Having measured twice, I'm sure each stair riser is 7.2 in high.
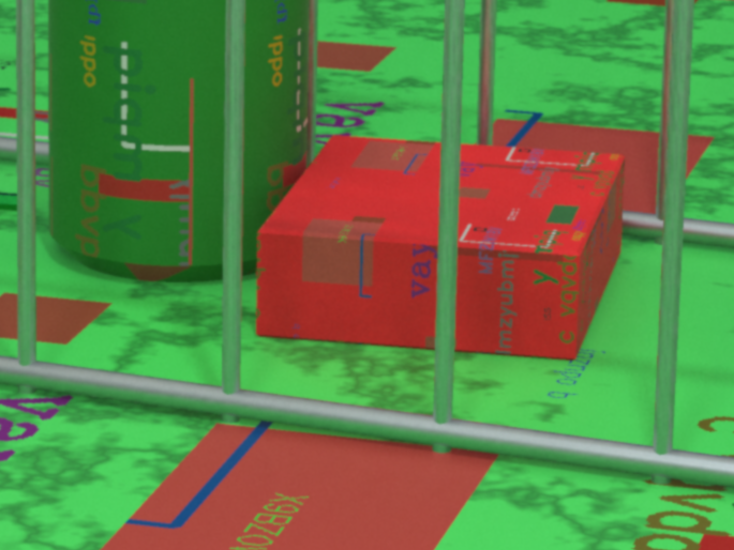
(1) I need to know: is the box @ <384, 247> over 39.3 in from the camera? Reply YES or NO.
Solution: NO
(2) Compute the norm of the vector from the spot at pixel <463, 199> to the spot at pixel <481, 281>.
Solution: About 1.6 in
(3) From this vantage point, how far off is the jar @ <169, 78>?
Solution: About 35.2 in
